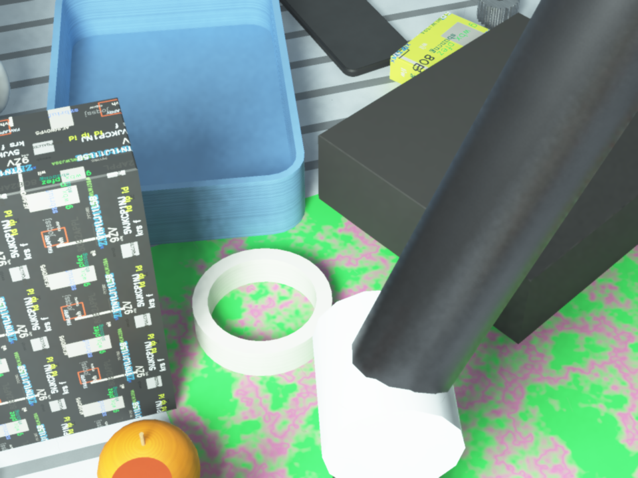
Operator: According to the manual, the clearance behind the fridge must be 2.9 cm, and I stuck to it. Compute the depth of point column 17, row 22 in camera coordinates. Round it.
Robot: That's 105 cm.
